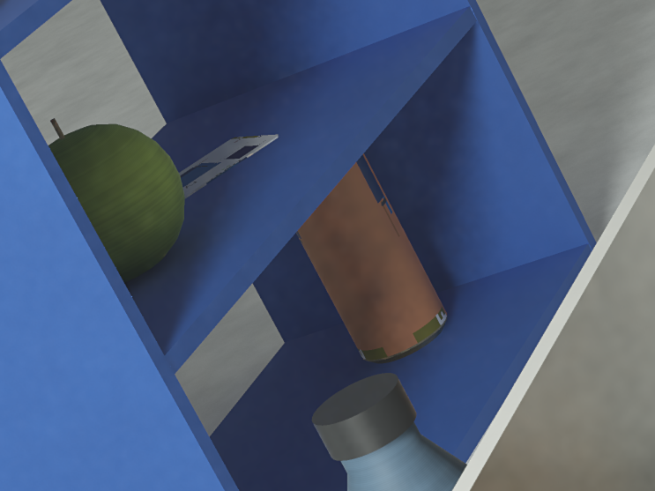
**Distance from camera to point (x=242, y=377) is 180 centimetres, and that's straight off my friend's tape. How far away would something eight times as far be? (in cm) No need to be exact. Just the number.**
1440

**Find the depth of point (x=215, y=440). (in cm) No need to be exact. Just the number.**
167

